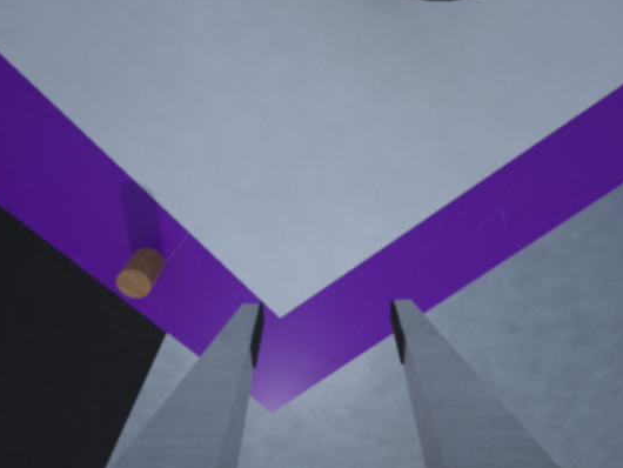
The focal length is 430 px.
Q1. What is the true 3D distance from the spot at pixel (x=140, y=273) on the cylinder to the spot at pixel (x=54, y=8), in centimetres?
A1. Approximately 13 cm.

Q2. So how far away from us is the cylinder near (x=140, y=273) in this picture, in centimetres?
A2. About 23.5 cm.

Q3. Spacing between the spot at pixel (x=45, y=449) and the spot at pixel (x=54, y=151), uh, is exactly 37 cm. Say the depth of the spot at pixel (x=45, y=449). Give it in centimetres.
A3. 45.2 cm from the camera.

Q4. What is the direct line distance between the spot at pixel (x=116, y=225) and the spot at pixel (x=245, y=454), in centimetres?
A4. 127.3 cm

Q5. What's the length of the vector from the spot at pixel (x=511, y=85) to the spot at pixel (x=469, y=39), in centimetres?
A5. I get 3.3 cm.

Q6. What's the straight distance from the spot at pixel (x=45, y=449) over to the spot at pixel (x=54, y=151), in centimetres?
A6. It's 37 cm.

